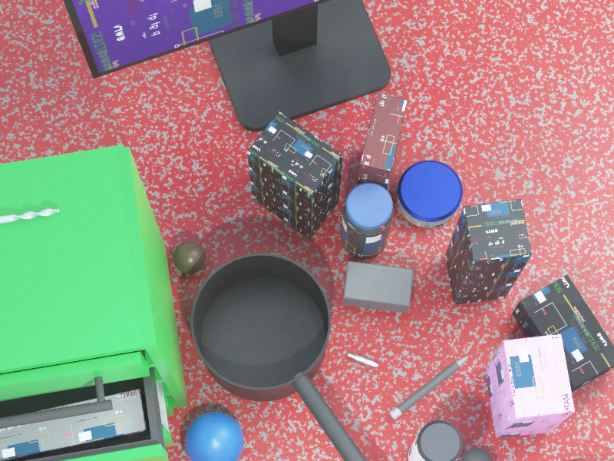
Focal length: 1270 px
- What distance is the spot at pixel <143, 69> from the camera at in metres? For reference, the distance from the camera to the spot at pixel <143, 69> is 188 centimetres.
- 1.88 m
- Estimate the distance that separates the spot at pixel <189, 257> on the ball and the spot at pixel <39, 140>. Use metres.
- 0.3 m
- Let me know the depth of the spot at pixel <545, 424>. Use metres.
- 1.64 m
